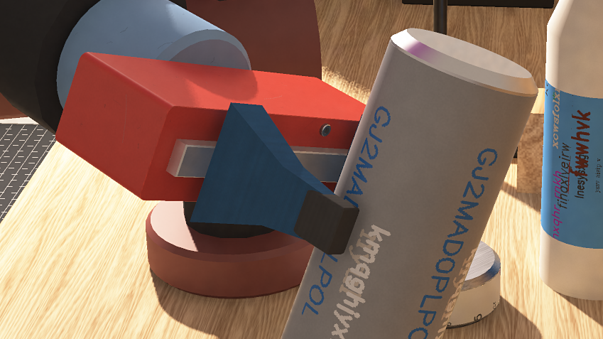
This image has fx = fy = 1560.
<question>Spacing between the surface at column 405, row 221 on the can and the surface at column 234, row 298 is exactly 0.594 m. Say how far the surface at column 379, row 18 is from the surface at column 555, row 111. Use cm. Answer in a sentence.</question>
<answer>I get 60.7 cm.</answer>
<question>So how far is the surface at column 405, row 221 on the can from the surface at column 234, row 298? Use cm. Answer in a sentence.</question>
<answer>You said it's 59.4 cm.</answer>
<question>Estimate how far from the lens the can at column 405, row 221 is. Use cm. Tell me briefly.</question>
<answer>51.6 cm.</answer>
